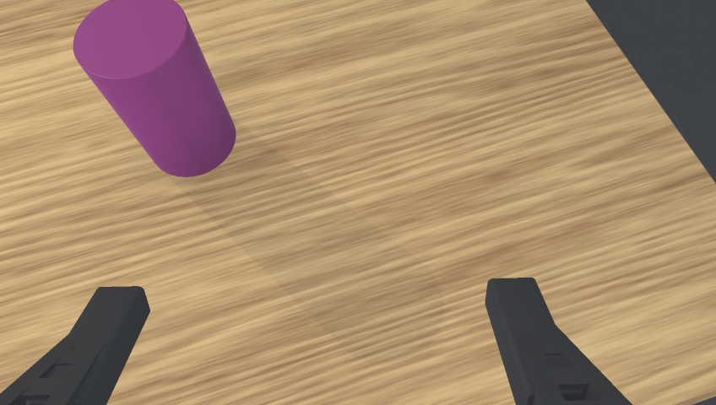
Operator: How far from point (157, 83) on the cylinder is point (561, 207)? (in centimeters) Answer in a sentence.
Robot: The 3D distance between point (157, 83) on the cylinder and point (561, 207) comes to 16.5 cm.
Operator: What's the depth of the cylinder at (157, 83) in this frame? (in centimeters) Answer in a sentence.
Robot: The scene depth at the cylinder at (157, 83) is 18.4 cm.
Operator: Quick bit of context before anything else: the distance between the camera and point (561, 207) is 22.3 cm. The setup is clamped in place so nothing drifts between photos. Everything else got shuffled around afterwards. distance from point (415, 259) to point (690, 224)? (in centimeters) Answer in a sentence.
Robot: The 3D distance between point (415, 259) and point (690, 224) comes to 11.3 cm.
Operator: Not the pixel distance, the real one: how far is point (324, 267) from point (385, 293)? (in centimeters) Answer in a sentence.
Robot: A string stretched from point (324, 267) to point (385, 293) would measure 2.7 cm.
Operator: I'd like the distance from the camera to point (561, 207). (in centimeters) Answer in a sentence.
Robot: The distance from the camera to point (561, 207) is 22.3 cm.
